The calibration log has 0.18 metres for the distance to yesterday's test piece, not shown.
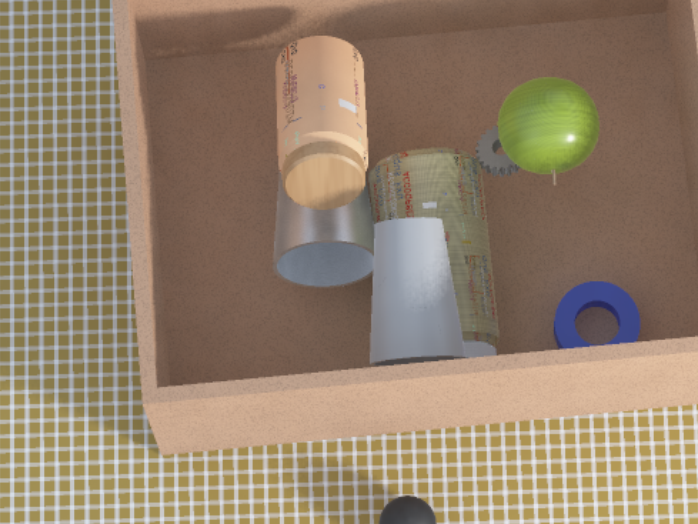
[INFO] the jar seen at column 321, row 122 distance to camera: 2.33 metres
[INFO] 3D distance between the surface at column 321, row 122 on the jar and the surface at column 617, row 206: 0.25 metres
